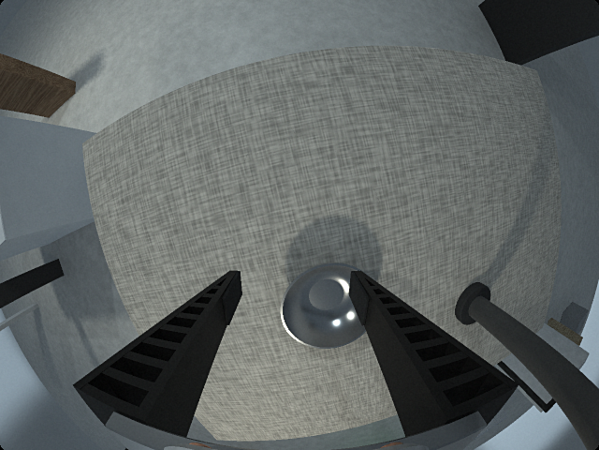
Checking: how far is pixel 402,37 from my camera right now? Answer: About 839 millimeters.
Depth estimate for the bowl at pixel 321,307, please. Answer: About 346 millimeters.
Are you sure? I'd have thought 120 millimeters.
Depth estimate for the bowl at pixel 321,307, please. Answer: About 346 millimeters.
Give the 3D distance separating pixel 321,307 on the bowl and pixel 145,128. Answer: About 403 millimeters.
